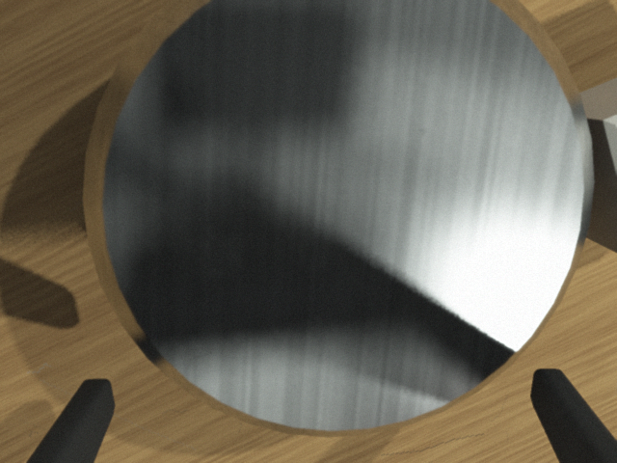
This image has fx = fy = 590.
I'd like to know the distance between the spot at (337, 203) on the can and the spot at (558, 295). 4.2 cm
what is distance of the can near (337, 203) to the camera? 9.3 cm
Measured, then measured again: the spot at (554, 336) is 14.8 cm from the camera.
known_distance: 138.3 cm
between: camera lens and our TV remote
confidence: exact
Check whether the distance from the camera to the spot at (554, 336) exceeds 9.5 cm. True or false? true
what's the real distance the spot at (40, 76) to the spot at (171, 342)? 6.4 cm
